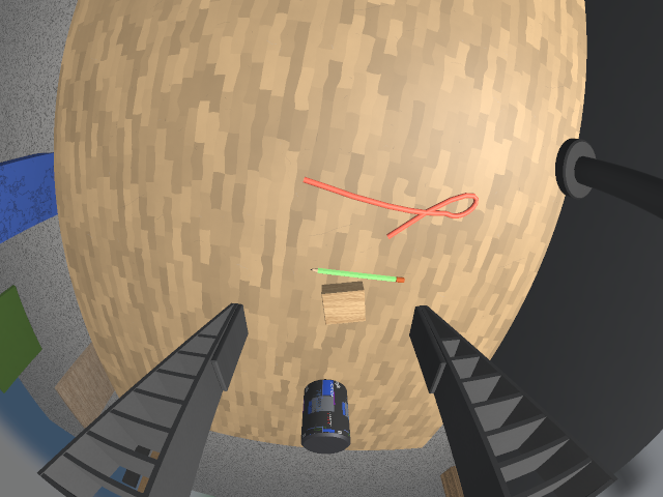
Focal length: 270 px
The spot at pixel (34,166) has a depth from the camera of 0.698 m.
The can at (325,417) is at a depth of 0.34 m.
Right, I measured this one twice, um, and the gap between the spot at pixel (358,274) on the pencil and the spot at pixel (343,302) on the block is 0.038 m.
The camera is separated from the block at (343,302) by 0.317 m.
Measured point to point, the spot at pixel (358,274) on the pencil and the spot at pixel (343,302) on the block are 0.038 m apart.
